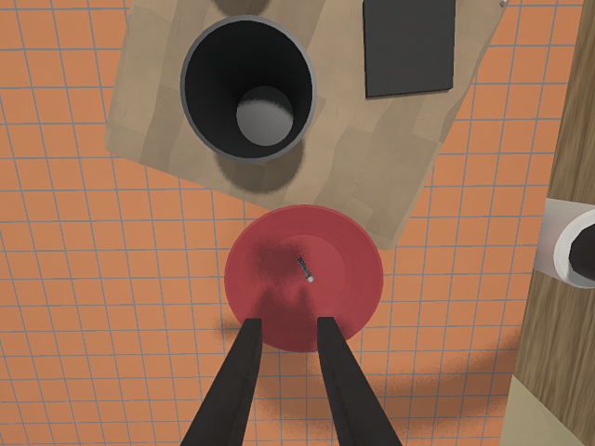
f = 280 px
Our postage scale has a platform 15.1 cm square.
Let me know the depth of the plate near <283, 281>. 31.1 cm
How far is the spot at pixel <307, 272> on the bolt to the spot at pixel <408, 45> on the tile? 24.2 cm
